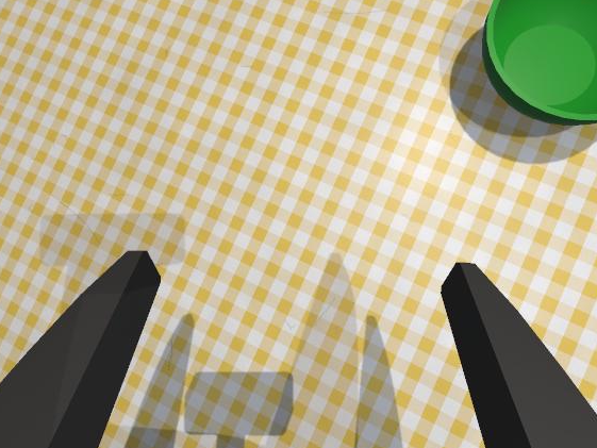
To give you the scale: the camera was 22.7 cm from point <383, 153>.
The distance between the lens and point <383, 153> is 22.7 cm.
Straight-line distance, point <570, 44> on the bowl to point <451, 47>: 7.5 cm.
